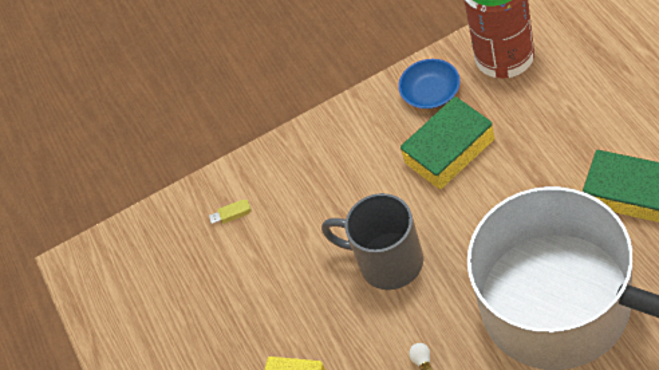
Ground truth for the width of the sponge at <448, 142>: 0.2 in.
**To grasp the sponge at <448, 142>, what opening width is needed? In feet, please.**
It looks closer to 0.2 ft, so I'd double-check that 0.2 in.

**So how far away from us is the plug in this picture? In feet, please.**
4.9 ft

